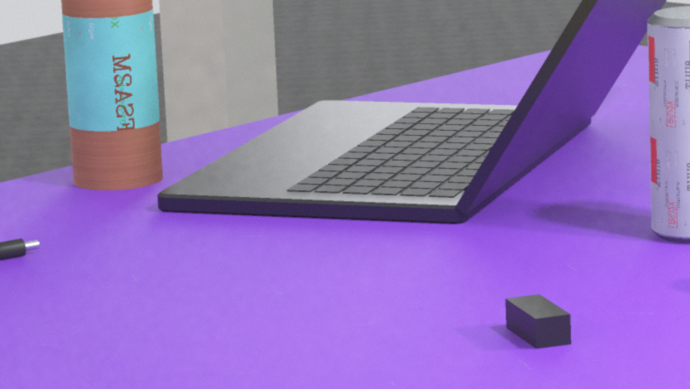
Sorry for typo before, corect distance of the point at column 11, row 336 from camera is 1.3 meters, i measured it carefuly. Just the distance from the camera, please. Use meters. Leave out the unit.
1.3
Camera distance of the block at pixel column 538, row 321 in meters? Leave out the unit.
1.24
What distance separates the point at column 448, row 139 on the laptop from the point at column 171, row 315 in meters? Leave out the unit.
0.34
